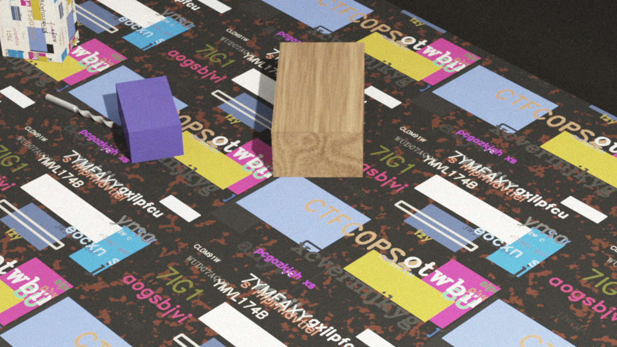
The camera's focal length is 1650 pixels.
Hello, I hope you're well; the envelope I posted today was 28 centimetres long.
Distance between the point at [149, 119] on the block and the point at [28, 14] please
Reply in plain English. The point at [149, 119] on the block and the point at [28, 14] are 15.4 centimetres apart.
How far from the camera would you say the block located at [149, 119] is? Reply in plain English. In camera coordinates, the block located at [149, 119] has a depth of 112.5 centimetres.
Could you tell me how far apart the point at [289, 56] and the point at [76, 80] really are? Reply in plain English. A string stretched from the point at [289, 56] to the point at [76, 80] would measure 16.5 centimetres.
